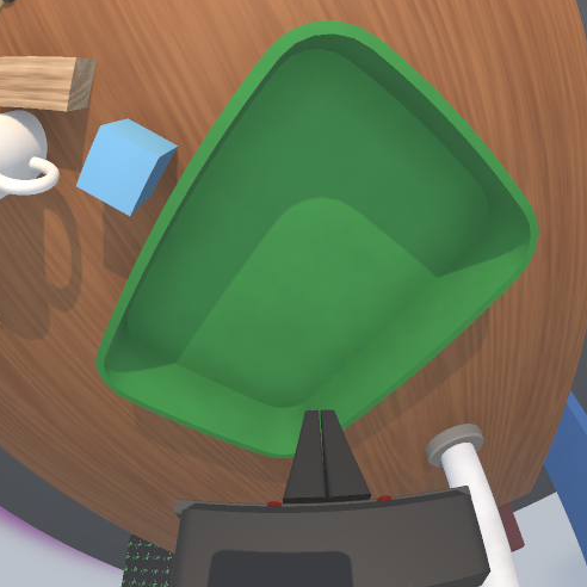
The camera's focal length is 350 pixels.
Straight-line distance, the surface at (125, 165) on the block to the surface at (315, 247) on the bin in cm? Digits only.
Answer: 15.2
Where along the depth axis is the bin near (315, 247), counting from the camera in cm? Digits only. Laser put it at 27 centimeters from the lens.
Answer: 27
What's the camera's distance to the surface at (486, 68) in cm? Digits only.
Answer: 19.5
